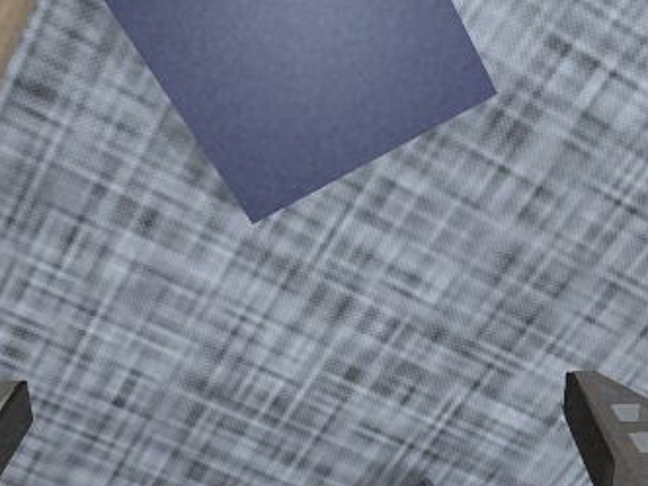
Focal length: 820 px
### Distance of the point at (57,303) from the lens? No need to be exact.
20 cm

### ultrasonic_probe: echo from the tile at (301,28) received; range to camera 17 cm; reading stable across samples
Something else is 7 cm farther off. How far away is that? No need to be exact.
24 cm

